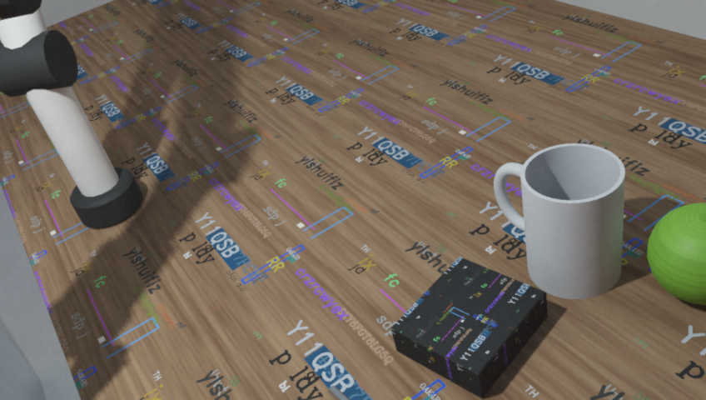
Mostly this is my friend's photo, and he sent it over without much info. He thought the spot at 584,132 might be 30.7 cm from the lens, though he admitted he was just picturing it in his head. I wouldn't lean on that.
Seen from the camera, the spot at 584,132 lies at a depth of 67.4 cm.
